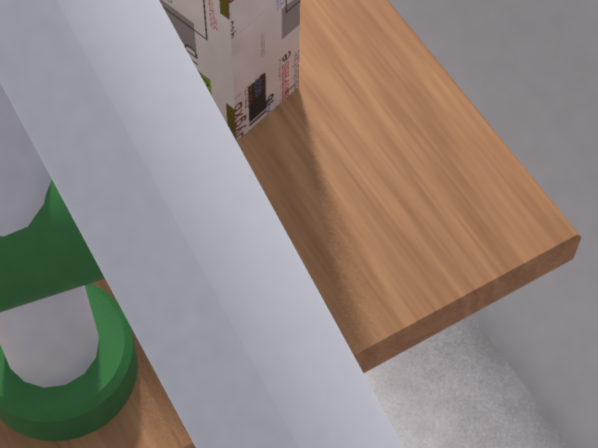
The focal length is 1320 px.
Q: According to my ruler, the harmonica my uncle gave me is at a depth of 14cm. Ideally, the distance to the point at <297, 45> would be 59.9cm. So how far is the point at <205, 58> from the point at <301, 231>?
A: 11.3cm
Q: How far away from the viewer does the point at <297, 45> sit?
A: 78.4cm
